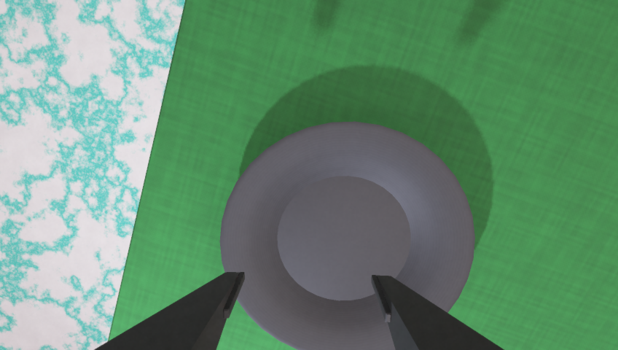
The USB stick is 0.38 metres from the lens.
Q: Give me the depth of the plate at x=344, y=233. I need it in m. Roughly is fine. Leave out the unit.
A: 0.2
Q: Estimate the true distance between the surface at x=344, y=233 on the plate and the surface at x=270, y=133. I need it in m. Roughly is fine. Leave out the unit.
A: 0.08
